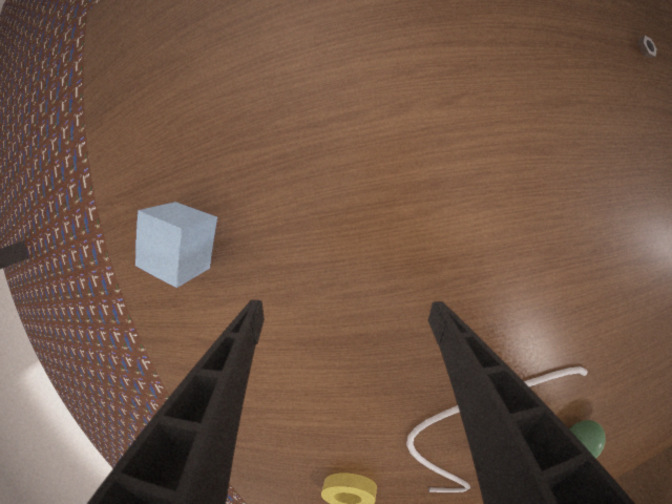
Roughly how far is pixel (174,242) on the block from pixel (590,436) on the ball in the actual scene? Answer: 38.2 cm or so.
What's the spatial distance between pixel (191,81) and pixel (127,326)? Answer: I'd say 177.5 cm.
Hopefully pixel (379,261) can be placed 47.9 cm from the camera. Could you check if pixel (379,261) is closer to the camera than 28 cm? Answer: yep
